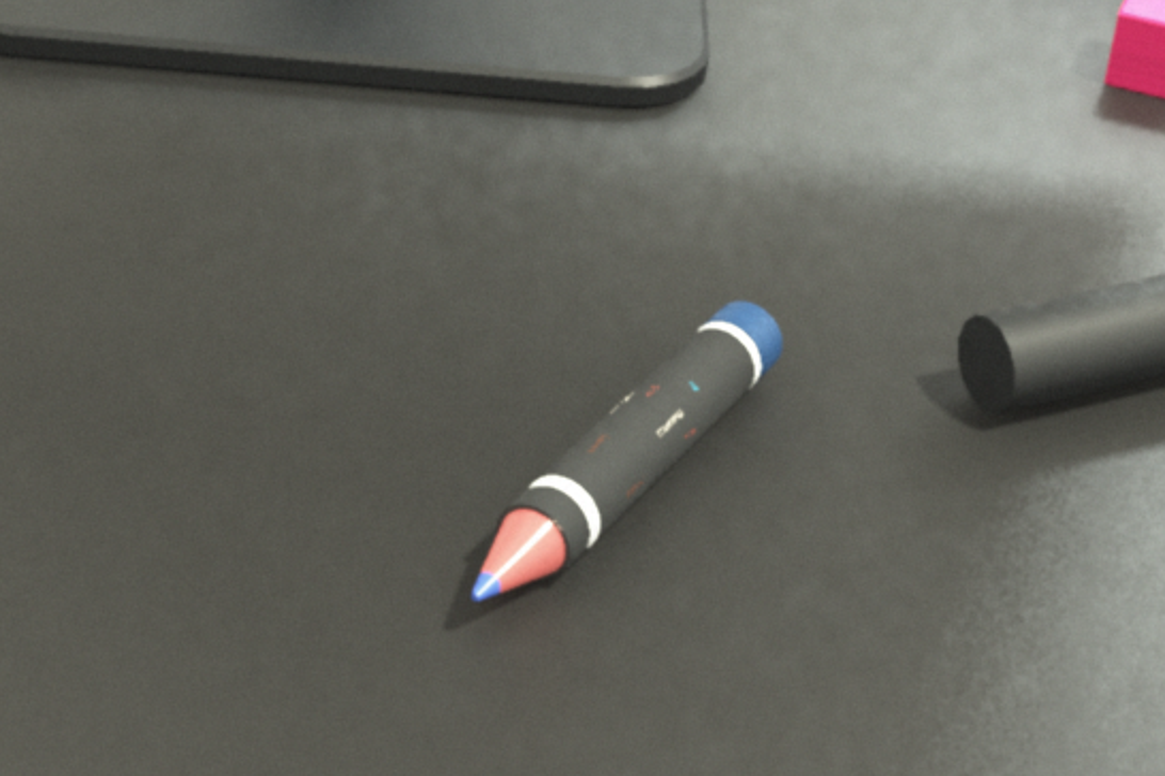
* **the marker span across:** 1.8 centimetres
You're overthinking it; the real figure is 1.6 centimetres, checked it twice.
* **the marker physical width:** 1.6 centimetres
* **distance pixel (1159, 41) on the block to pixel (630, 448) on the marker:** 24.5 centimetres
